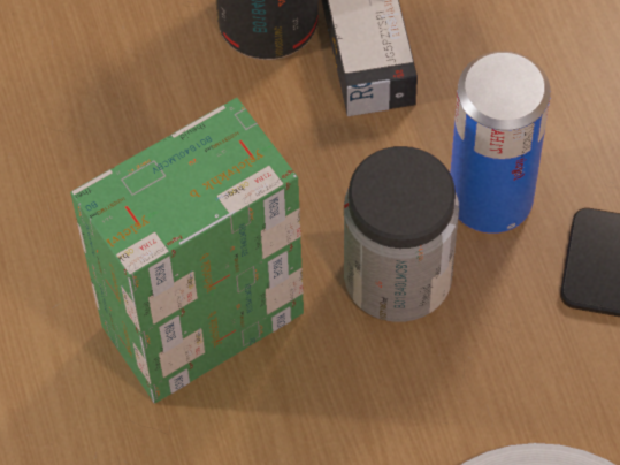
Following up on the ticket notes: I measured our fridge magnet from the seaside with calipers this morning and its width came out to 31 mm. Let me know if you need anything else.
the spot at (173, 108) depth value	1354 mm
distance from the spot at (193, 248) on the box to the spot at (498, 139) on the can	195 mm
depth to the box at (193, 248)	1128 mm
